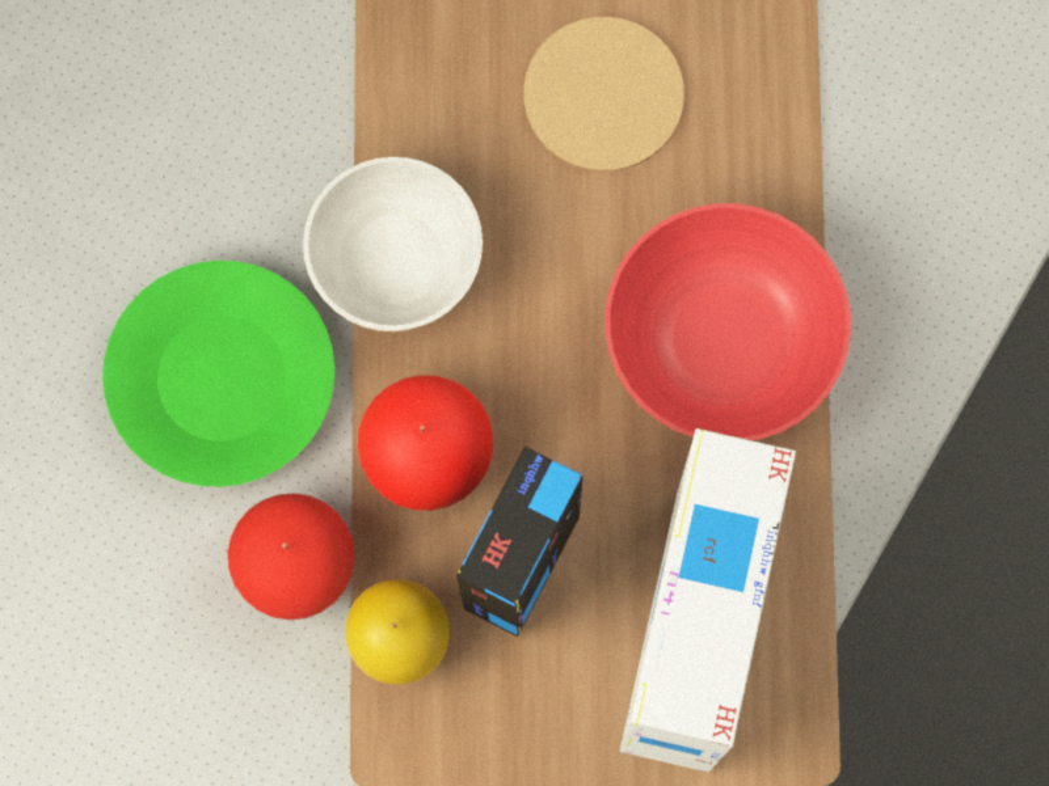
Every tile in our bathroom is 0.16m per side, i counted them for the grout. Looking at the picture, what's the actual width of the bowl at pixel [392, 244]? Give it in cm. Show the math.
Distance from the camera ≈ 166.1 cm
Opposite edges: (331, 182), (454, 304)
Size in the image = √((454 − 331)² + (304 − 182)²) = 173 px
Focal length ≈ 2690 px
Physical size = distance from the camera × size in the image ÷ focal length = 166.1 × 173 ÷ 2690 = 10.7 cm
